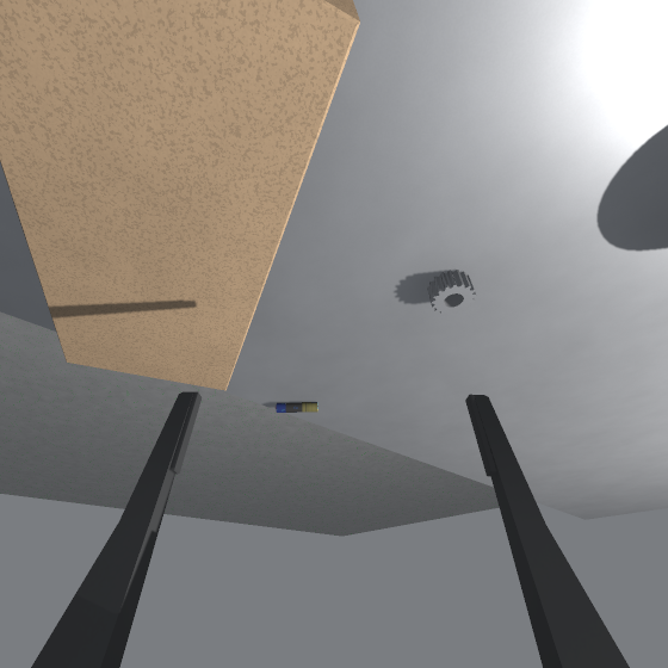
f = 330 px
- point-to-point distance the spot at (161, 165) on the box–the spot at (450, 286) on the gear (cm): 16.8
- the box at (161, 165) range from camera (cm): 11.4
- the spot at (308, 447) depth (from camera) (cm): 236.2
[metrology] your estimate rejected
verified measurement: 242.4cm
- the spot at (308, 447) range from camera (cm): 242.4
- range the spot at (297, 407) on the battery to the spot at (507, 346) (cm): 21.4
